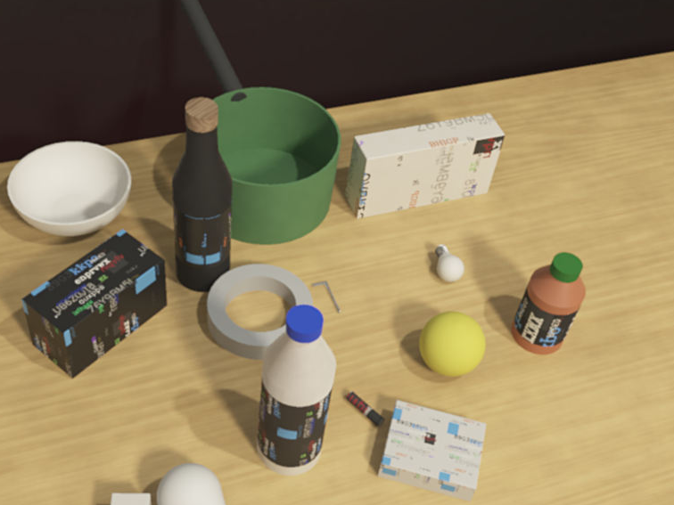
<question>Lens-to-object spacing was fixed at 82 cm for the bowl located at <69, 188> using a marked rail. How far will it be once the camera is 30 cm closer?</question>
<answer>52 cm.</answer>
